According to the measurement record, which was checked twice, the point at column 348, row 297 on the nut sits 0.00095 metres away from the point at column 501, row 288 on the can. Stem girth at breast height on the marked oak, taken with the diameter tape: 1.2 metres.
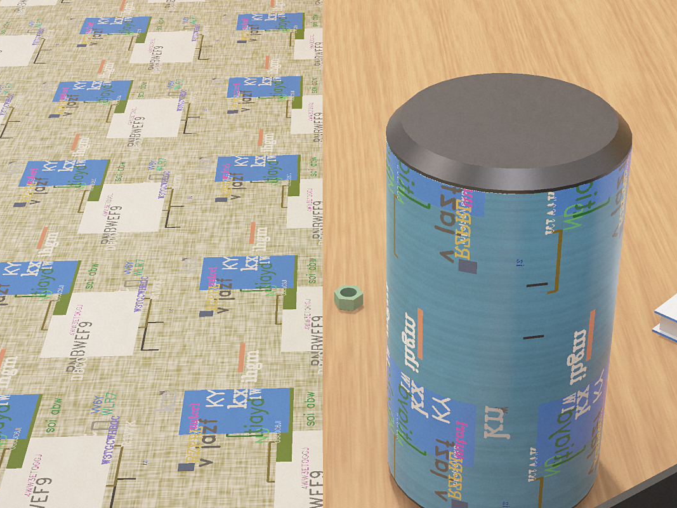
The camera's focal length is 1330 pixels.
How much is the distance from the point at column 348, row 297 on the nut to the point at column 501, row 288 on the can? Roughly 0.154 metres. The 0.00095 metres figure must have the wrong number or unit.
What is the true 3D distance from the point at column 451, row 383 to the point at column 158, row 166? 2.023 metres.
